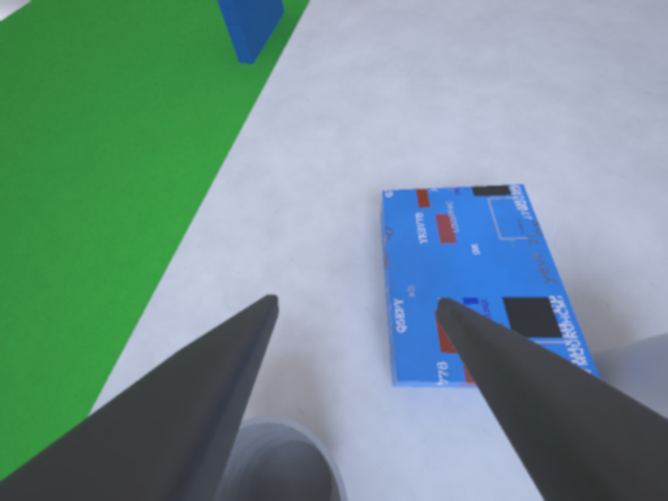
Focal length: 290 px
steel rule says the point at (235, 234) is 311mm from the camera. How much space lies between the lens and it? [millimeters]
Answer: 311mm
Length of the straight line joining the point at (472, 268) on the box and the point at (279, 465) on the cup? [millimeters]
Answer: 200mm
